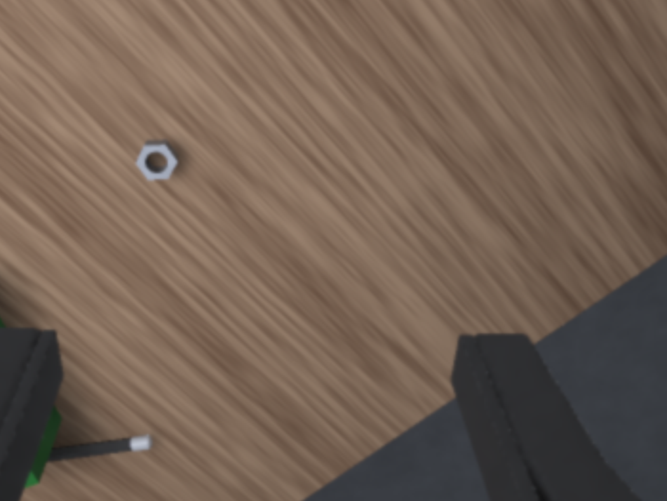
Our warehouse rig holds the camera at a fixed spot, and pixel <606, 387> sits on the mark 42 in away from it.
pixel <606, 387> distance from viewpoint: 42 in
